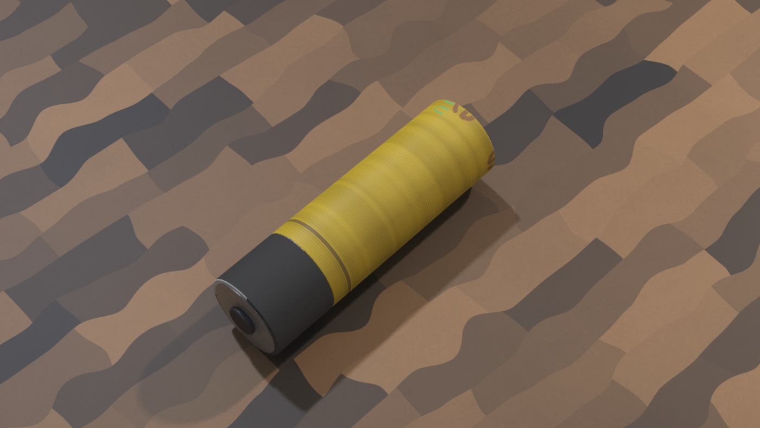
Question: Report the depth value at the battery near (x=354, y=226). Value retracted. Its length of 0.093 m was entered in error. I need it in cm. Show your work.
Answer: True span ≈ 7.3 cm
Edge pixels: (235, 326), (479, 122)
Span in pixels = √((479 − 235)² + (326 − 122)²) = 318 px
Focal length ≈ 1300 px
Depth = focal length × true span ÷ span in pixels = 1300 × 7.3 ÷ 318 = 29.8 cm
